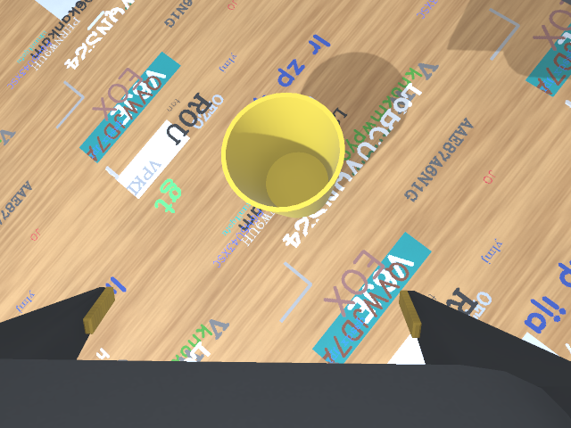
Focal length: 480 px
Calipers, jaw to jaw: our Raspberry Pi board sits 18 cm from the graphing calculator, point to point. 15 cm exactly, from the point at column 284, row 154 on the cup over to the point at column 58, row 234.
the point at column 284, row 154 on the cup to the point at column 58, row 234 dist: 15 cm
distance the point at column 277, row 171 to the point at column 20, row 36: 21 cm
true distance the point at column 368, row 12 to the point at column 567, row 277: 19 cm
